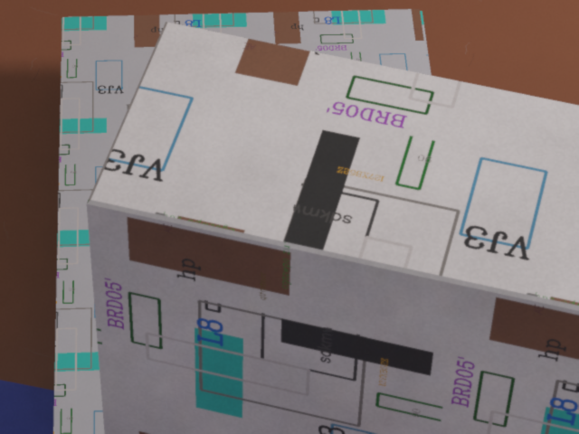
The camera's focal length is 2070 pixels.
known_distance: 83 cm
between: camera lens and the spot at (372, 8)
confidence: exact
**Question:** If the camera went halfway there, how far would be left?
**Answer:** It works out to 41.5 cm.

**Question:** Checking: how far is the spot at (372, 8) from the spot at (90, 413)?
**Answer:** I get 24.3 cm.

